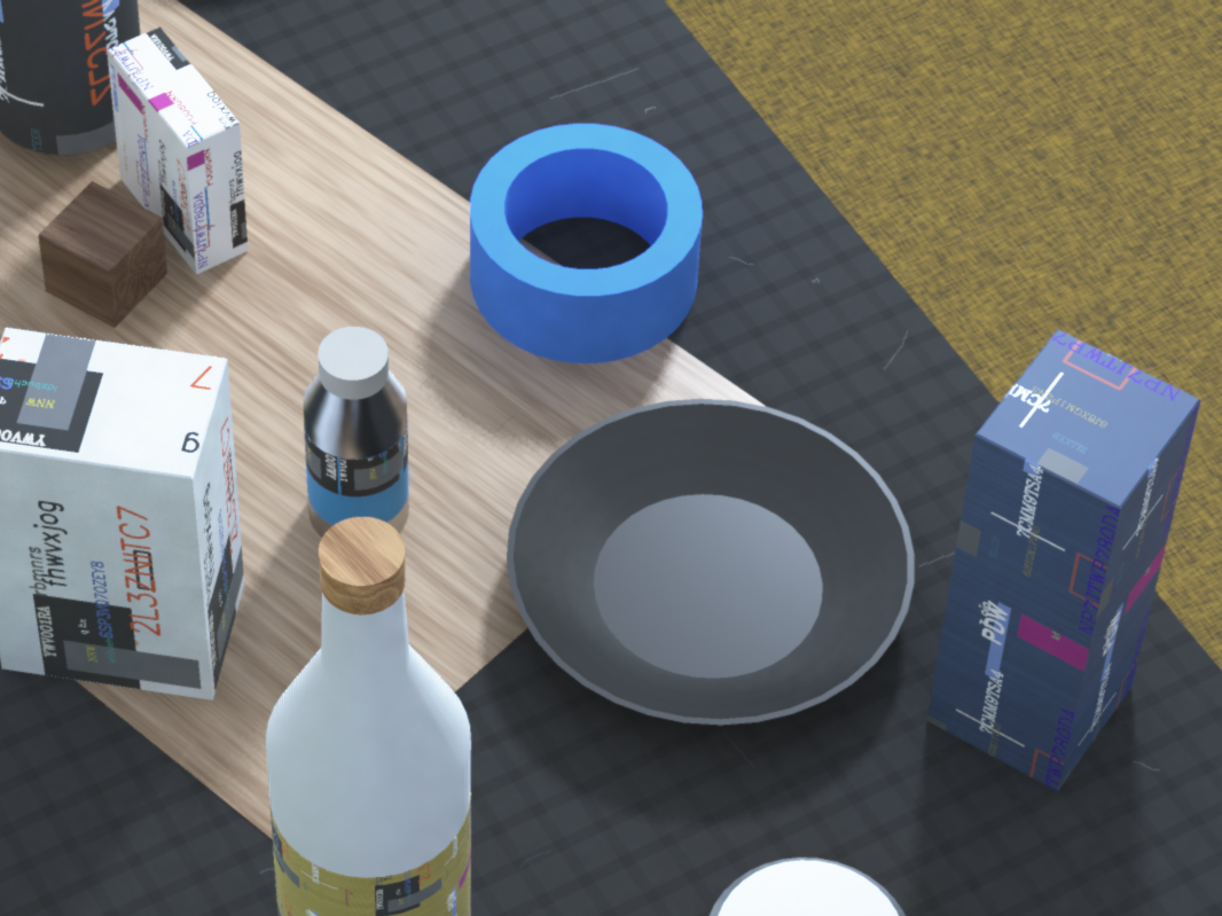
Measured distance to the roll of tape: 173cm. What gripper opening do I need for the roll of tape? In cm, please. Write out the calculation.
Depth: about 173.0 cm, as given
Edge pixels: (470, 243), (699, 243)
Size in the image = 699 - 470 = 229 px
Focal length: about 3770 px
True size = depth * size in the image / focal length = 173.0 * 229 / 3770 = 10.5 cm
